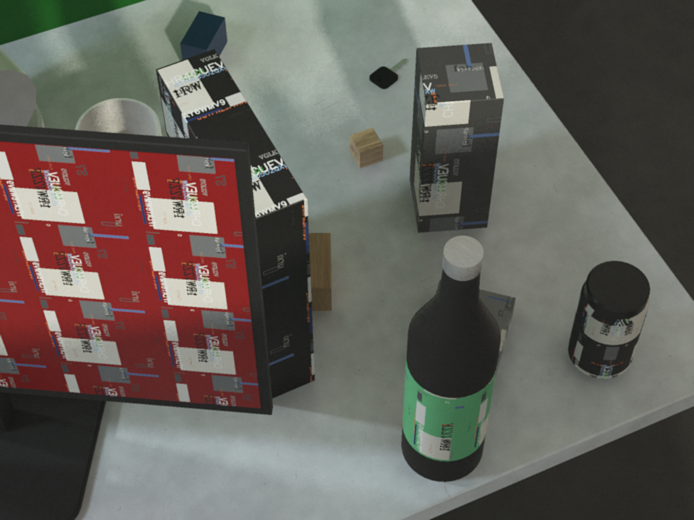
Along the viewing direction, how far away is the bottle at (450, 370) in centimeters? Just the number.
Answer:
109.5
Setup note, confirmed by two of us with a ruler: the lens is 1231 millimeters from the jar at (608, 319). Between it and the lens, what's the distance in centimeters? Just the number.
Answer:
123.1
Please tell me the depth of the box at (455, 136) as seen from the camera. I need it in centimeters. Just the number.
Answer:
129.7
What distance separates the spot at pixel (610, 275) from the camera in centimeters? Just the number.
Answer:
124
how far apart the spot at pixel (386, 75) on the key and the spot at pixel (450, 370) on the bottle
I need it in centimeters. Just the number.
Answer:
53.9
